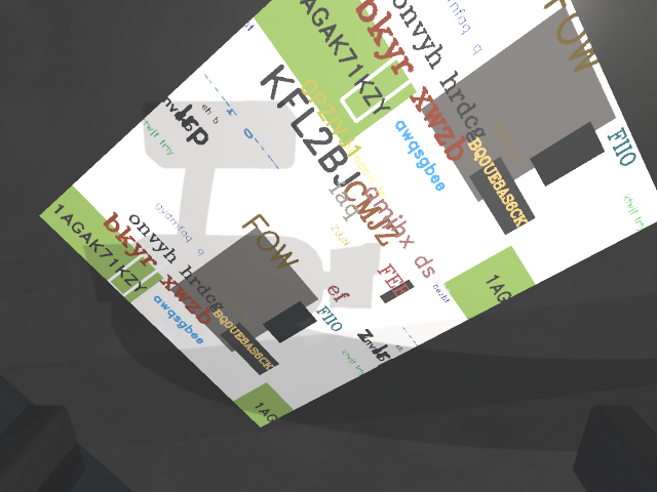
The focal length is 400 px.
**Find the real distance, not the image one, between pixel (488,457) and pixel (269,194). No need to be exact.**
It's about 26 cm.

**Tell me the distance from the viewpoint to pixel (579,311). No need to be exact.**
Estimated at 24 cm.

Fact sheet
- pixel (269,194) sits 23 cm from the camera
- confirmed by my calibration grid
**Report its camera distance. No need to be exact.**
The depth is 23 cm.

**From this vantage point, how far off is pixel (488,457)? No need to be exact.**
It's 30 cm away.

